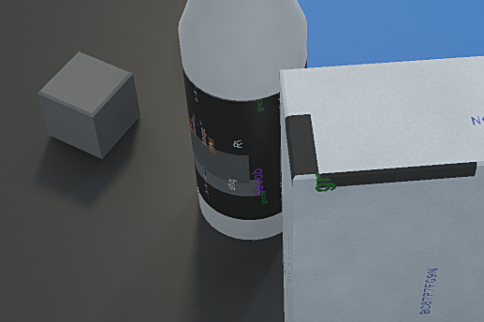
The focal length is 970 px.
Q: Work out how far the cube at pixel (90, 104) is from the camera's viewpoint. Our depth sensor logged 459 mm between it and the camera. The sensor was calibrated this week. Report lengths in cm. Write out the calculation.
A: Distance from the camera = 45.9 cm (from the question)
There's nothing to calculate: the depth is 45.9 cm.
